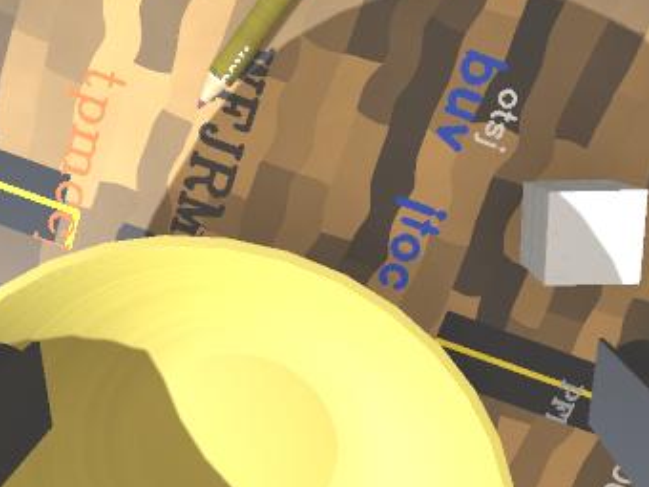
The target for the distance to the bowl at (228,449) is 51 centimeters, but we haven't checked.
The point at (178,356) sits 23 centimeters from the camera.
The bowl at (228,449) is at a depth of 23 centimeters.
